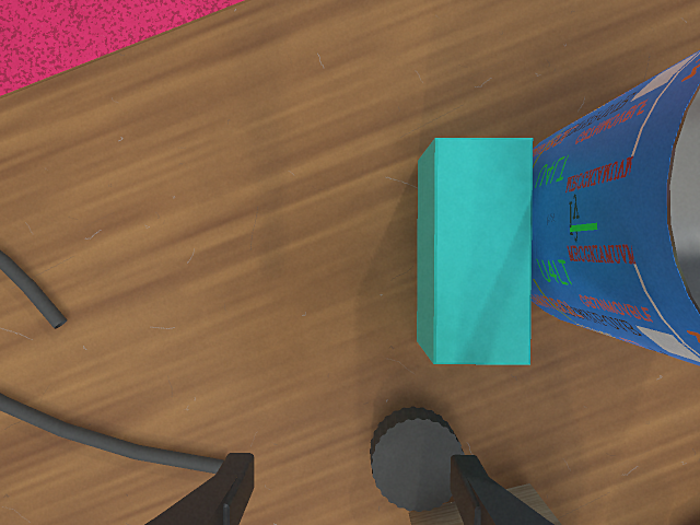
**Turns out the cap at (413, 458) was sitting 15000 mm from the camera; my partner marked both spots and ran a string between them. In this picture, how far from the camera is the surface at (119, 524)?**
roughly 197 mm

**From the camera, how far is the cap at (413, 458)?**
I think there's been a mix-up: it looks like 182 mm, not 15000 mm.

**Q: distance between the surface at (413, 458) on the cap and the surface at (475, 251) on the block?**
roughly 78 mm

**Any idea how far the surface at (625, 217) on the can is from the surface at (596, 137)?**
roughly 30 mm

